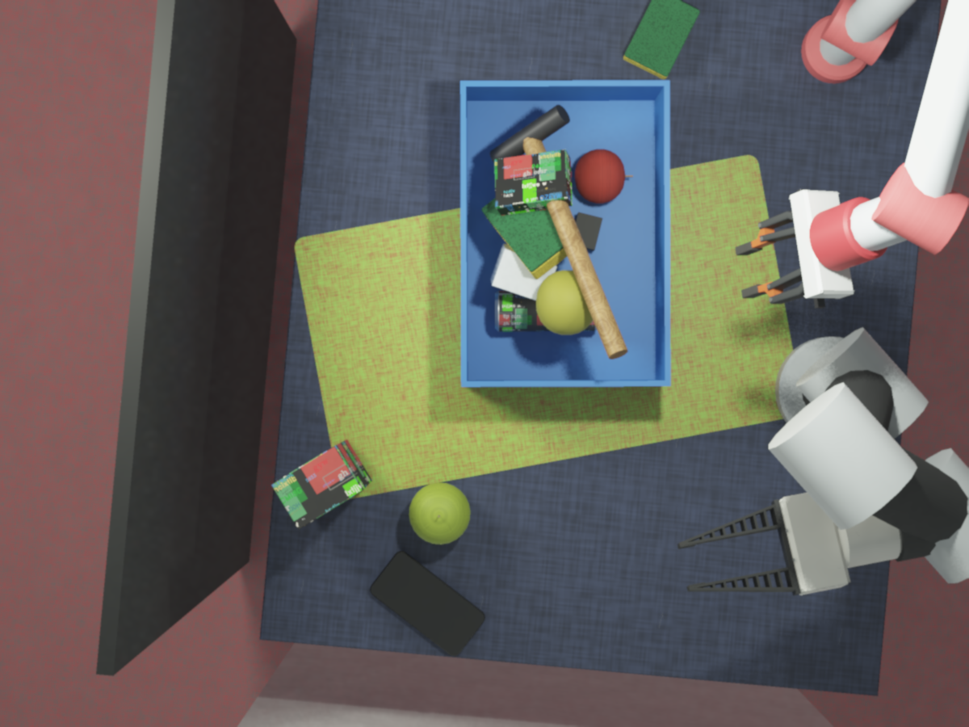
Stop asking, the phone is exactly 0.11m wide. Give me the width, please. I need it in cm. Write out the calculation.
Real span = 11.0 cm (your figure)
No estimate is needed, so the answer is 11.0 cm.
